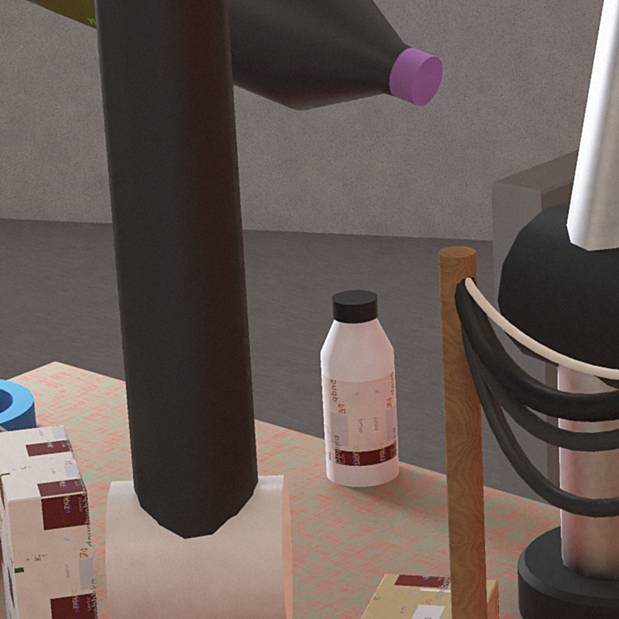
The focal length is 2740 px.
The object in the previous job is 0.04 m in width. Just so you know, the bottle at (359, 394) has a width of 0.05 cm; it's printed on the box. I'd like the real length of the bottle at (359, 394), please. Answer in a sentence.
I make the bottle at (359, 394) about 0.13 m.
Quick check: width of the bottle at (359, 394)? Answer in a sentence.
0.05 cm can't be right. It looks like about 0.05 m.
